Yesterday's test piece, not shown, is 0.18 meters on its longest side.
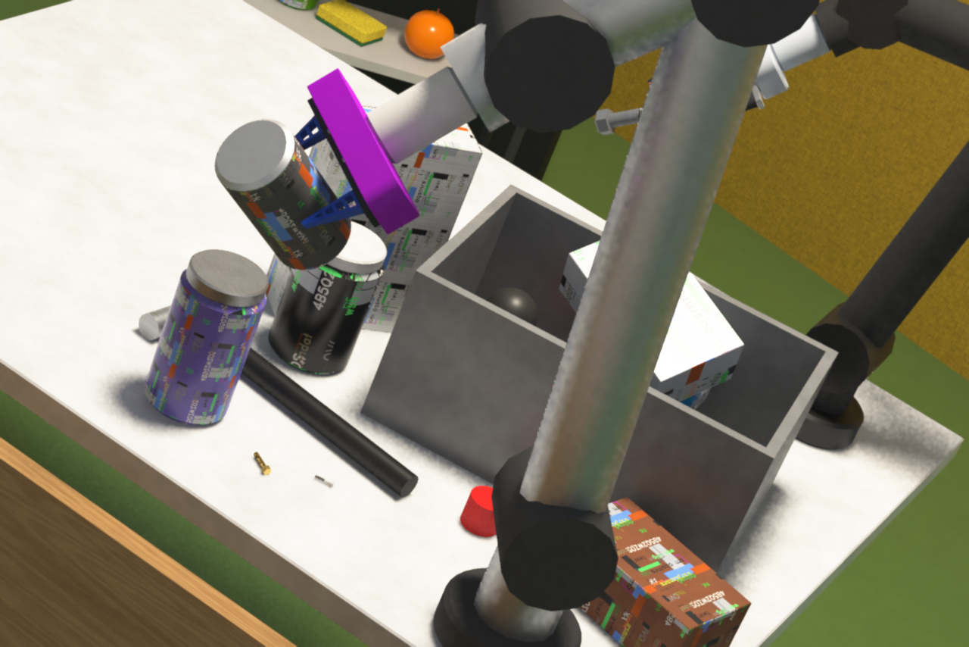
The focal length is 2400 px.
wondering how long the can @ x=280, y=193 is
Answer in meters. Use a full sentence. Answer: Along its longest axis, the can @ x=280, y=193 measures 0.13 meters.
